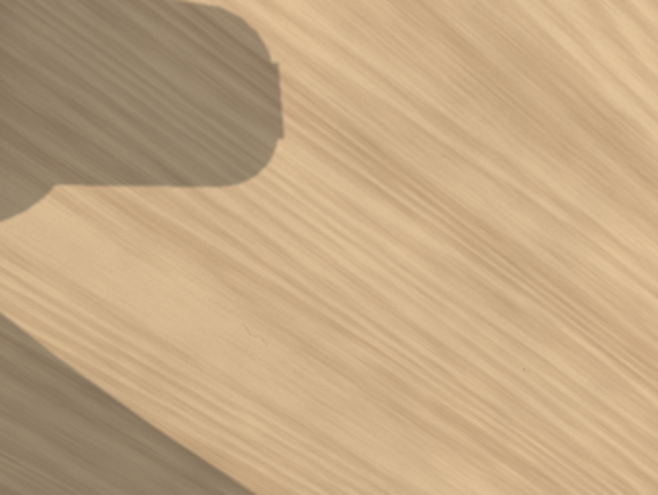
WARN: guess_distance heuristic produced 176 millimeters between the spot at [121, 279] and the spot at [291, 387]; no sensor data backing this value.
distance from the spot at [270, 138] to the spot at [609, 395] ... 128 millimeters
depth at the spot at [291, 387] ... 273 millimeters
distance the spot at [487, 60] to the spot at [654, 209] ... 64 millimeters
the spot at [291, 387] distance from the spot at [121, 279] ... 59 millimeters
